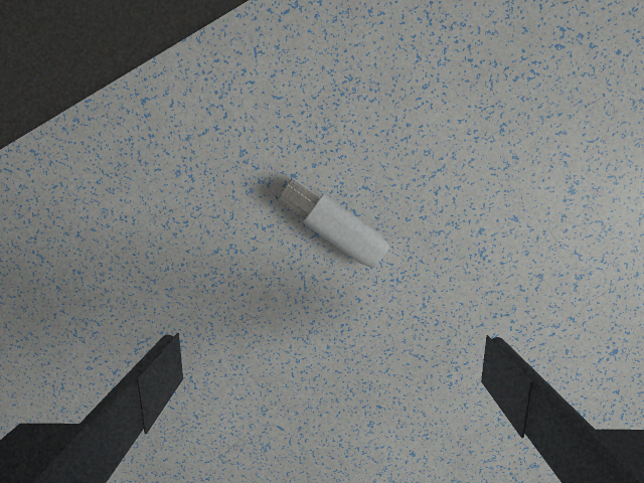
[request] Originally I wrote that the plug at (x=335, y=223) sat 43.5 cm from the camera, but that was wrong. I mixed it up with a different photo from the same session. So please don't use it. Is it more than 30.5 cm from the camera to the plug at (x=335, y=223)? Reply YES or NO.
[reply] NO
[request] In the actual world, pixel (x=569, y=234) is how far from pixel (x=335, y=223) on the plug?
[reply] About 10.8 cm apart.
